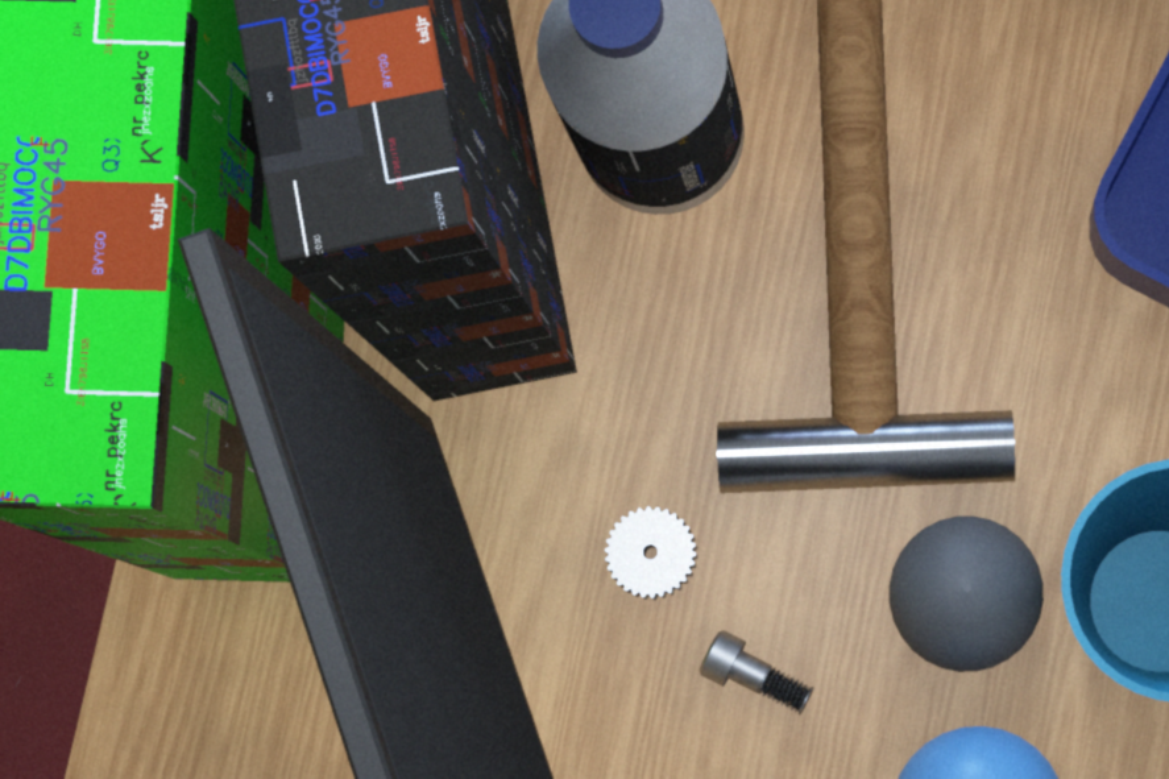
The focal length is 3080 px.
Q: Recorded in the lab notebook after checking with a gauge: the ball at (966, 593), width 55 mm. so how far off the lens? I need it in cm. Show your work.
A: Real size = 5.5 cm (your figure)
Endpoints: (890, 594), (1043, 594)
Size in the image = 1043 - 890 = 153 px
Distance = focal length * real size / size in the image = 3080 * 5.5 / 153 = 110.7 cm
